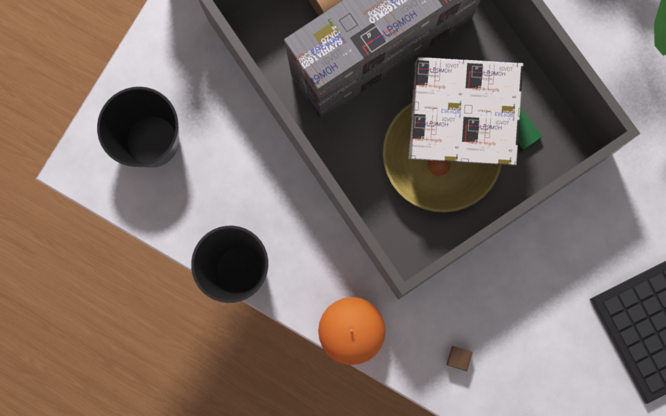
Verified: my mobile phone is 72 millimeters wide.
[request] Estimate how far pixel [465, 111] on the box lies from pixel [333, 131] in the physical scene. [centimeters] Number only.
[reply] 18.4
